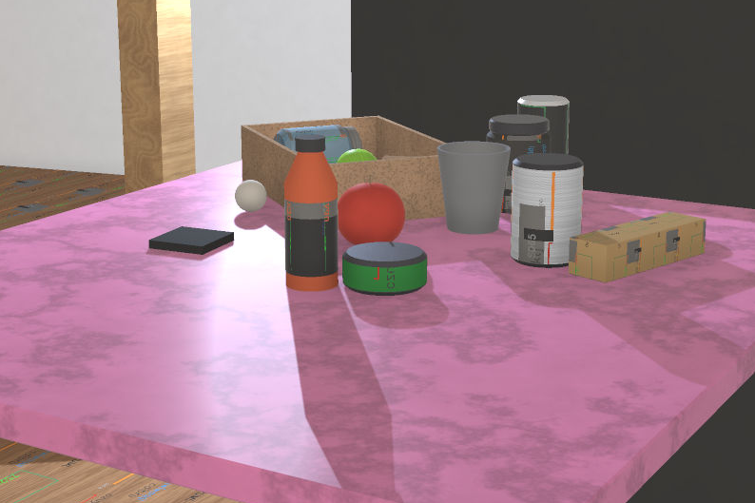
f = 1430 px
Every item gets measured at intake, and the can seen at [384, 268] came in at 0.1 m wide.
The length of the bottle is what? The true length of the bottle, not its pixel size, is 0.19 m.
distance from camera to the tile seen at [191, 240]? The distance from the camera to the tile seen at [191, 240] is 1.93 m.
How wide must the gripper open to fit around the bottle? The bottle measures 0.06 m across.
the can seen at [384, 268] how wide The width across the can seen at [384, 268] works out to 0.1 m.
